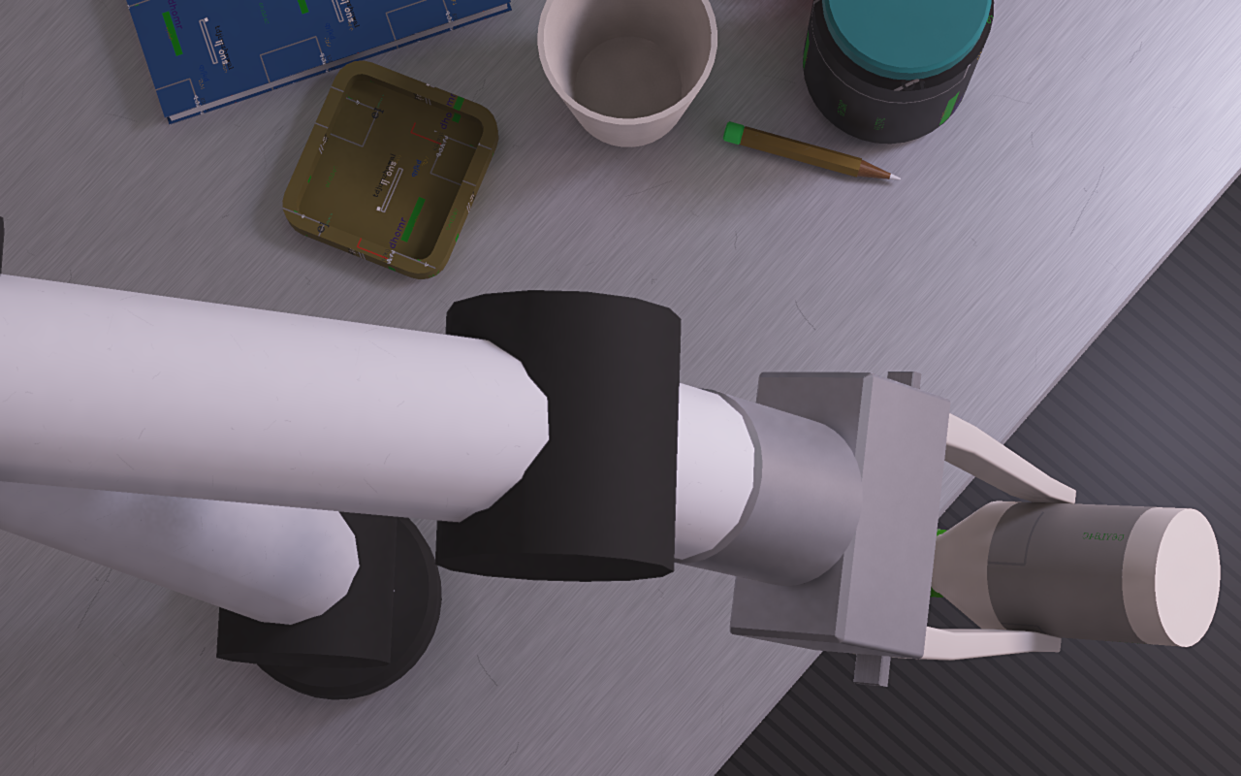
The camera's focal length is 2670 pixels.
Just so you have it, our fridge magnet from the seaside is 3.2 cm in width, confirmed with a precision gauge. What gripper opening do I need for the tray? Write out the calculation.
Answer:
Depth ≈ 137.9 cm
Endpoints: (309, 135), (471, 203)
Size in the image = √((471 - 309)² + (203 - 135)²) = 176 px
Physical size = depth · size in the image / focal length = 137.9 · 176 / 2670 = 9.1 cm
